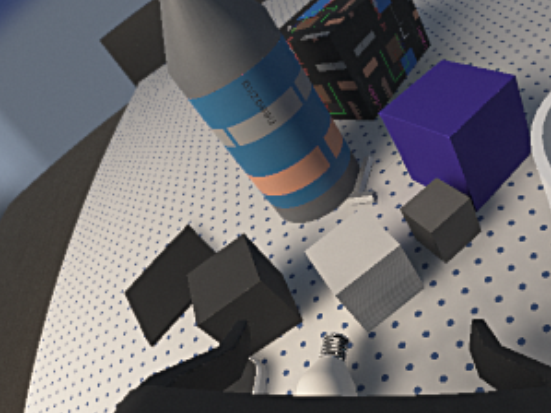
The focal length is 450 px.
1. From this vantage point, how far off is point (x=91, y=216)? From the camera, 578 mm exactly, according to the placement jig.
578 mm.
